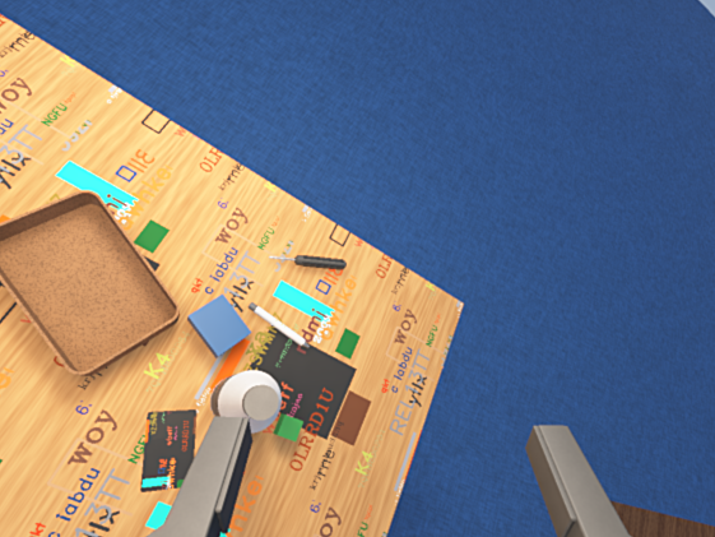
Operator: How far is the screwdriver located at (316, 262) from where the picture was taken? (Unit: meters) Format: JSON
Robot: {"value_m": 0.603}
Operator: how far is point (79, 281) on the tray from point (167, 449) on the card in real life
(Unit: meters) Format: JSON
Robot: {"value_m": 0.222}
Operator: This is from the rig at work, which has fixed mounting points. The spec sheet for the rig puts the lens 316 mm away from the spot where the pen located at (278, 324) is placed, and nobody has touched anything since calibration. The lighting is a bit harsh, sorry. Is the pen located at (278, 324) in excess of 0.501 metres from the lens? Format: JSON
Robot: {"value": false}
